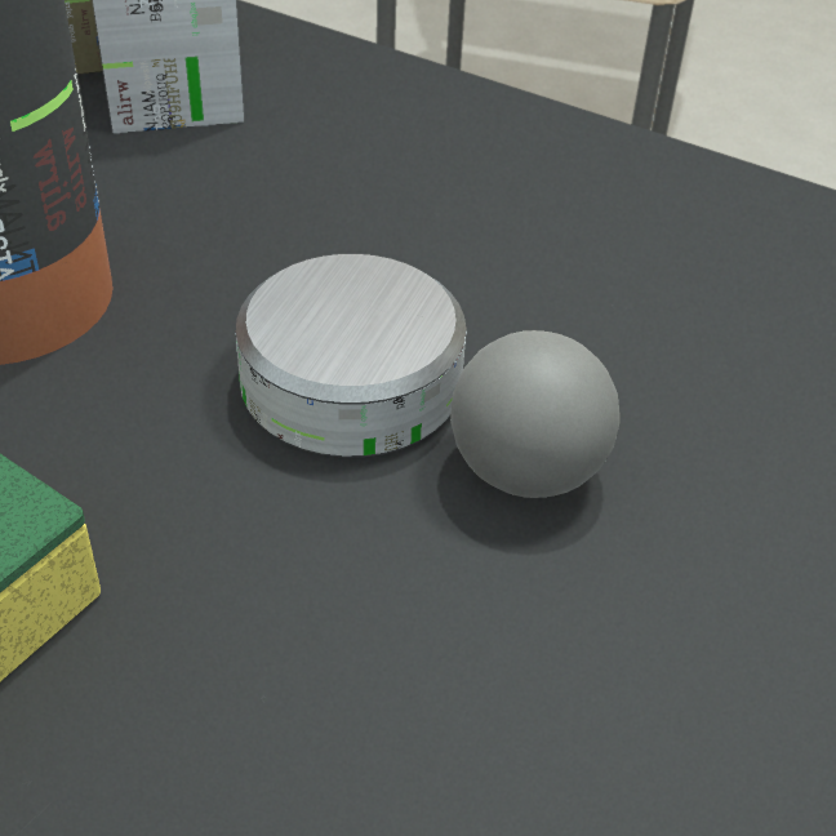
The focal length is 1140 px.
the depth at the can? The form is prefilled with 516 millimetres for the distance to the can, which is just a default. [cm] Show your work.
True size ≈ 8.1 cm
Endpoints: (238, 356), (463, 356)
Apparent size = 463 - 238 = 225 px
Distance from the camera = focal length * true size / apparent size = 1140 * 8.1 / 225 = 41.0 cm
